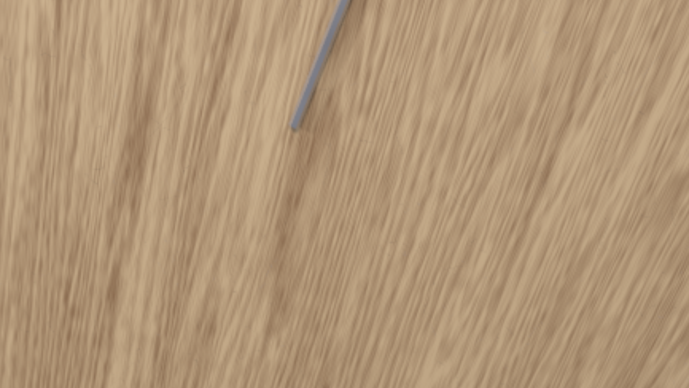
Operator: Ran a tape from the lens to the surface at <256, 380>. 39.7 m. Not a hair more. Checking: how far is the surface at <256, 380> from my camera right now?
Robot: Roughly 39.7 cm. The 39.7 m figure must have the wrong number or unit.
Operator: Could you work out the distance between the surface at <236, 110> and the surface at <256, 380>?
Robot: roughly 17.1 cm
